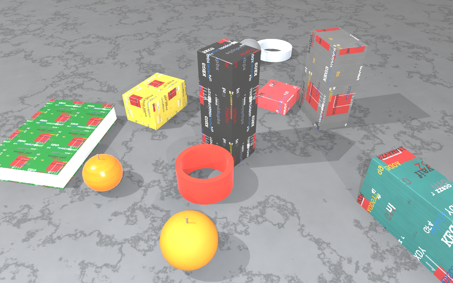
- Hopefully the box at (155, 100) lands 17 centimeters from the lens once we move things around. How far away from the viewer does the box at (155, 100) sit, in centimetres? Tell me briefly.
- Roughly 65.7 cm from the viewpoint.
